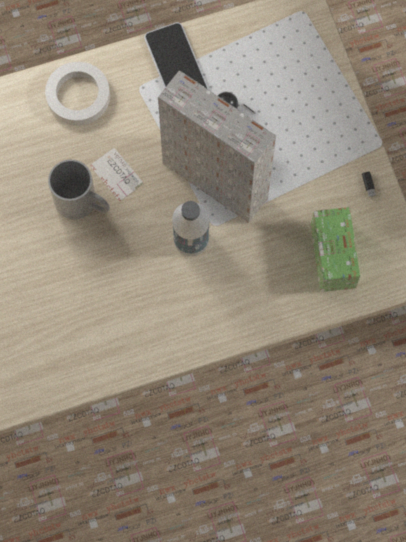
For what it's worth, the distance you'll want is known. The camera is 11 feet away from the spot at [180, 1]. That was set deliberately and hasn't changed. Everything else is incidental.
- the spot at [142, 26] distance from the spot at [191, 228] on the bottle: 4 feet
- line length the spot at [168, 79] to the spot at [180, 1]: 3 feet
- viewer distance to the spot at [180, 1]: 11 feet
